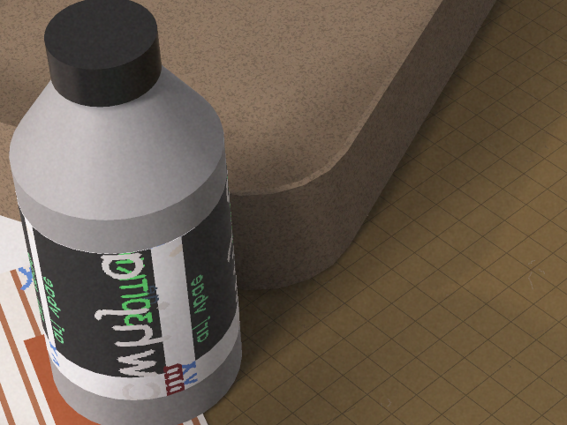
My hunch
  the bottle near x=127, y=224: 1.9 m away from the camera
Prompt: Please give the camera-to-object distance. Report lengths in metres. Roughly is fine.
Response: 0.48

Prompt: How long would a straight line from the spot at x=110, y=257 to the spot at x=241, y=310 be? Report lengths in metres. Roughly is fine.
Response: 0.1

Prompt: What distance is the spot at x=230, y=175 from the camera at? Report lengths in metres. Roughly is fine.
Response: 0.62

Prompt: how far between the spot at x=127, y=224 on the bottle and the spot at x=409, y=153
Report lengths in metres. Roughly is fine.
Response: 0.17

